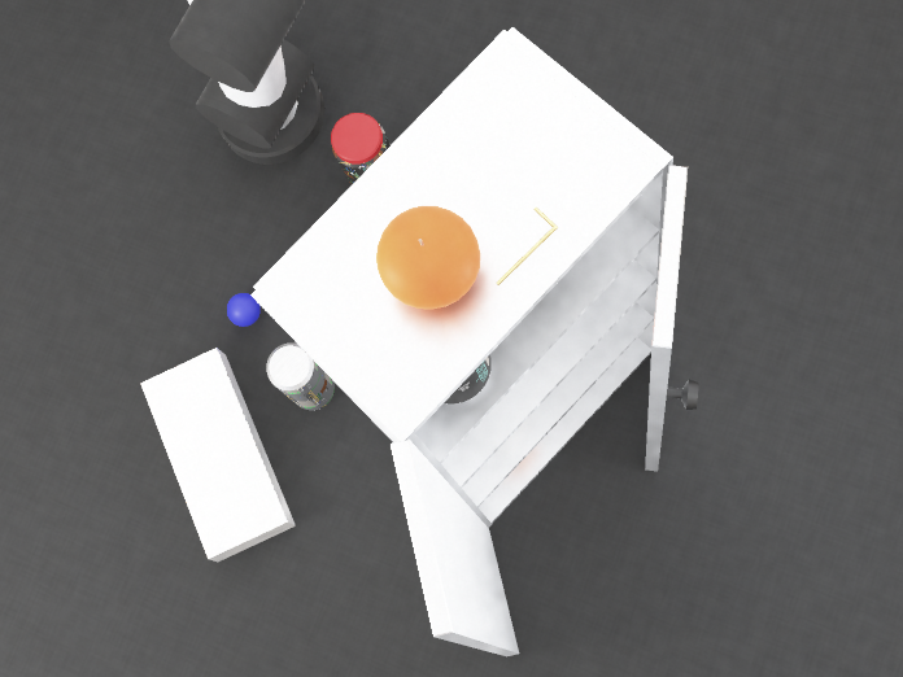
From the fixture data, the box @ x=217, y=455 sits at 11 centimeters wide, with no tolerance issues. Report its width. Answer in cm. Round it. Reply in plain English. 11 centimeters wide.
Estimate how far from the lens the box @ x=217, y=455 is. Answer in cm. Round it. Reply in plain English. The camera is 187 centimeters from the box @ x=217, y=455.
